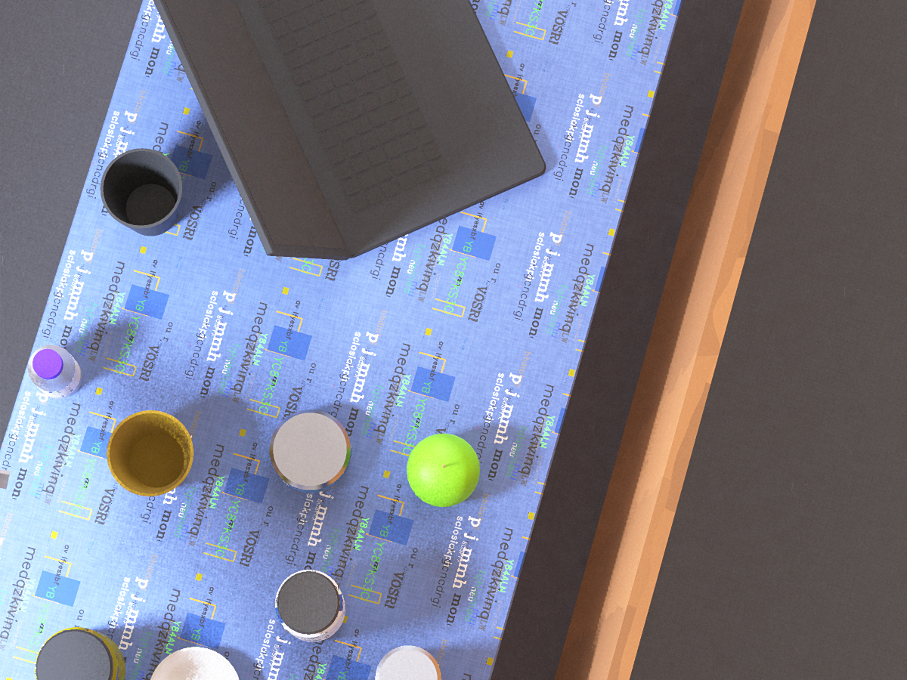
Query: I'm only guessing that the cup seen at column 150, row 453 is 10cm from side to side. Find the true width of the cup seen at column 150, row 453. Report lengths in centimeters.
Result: Just about 9cm.
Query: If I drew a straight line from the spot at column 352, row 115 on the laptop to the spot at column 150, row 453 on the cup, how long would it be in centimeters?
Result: It's about 42cm.
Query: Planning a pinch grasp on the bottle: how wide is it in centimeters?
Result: Somewhere near 5cm.
